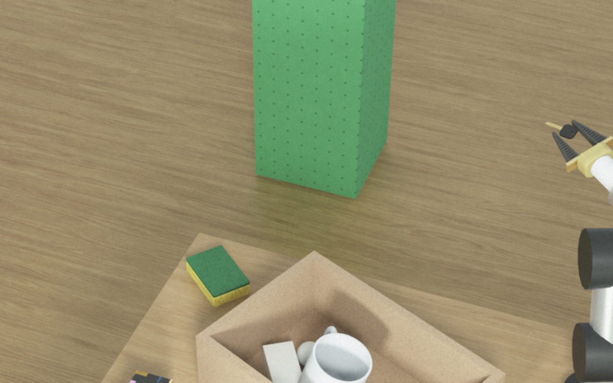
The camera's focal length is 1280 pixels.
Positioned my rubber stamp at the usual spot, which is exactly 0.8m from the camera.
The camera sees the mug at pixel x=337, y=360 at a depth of 1.96m.
